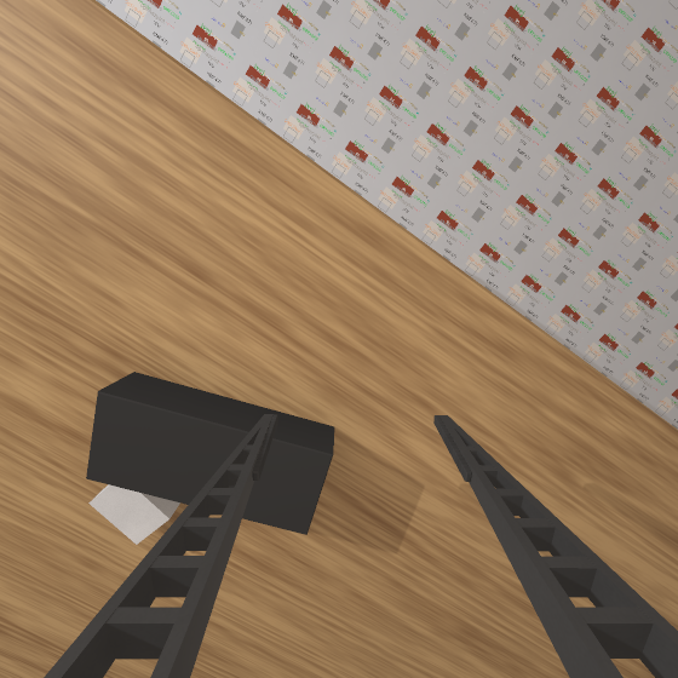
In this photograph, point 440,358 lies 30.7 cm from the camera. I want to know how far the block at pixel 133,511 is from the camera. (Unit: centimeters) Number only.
31.8

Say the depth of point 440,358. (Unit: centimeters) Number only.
30.7

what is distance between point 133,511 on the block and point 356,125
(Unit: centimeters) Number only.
129.9

